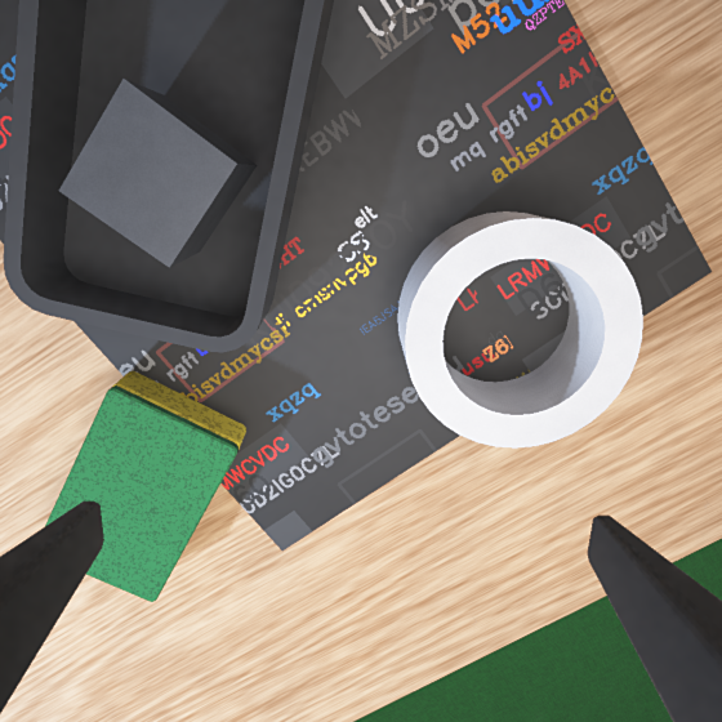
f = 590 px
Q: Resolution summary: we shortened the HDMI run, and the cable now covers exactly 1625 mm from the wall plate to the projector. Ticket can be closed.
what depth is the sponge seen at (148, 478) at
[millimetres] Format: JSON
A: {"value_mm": 314}
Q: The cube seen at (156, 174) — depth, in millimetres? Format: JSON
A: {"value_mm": 243}
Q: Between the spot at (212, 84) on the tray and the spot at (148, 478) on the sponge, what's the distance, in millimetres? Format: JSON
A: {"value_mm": 202}
